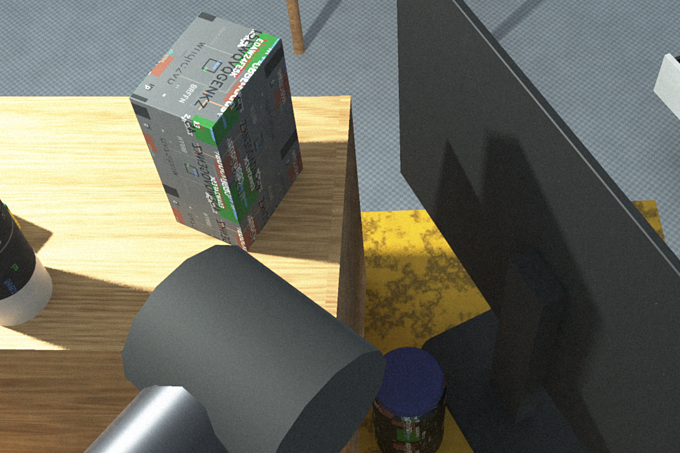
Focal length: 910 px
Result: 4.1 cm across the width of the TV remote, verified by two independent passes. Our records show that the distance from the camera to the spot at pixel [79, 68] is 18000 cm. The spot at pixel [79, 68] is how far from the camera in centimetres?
About 233.3 cm, going by the photo. Is 18000 cm a typo?
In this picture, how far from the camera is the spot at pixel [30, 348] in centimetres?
I'd say 72.8 cm.
